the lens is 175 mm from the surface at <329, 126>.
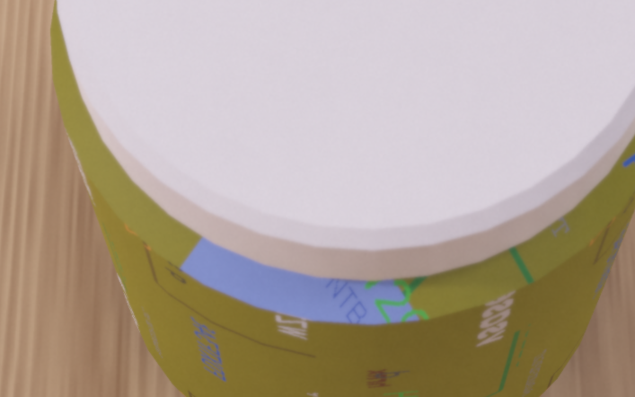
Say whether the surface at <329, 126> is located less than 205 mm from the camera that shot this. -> yes
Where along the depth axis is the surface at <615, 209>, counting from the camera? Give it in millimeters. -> 188
